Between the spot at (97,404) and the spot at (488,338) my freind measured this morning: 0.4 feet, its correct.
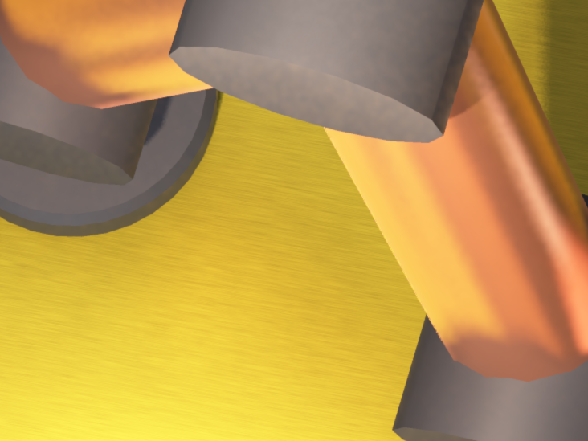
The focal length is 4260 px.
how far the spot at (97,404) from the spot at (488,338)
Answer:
The stated value is 0.4 feet.
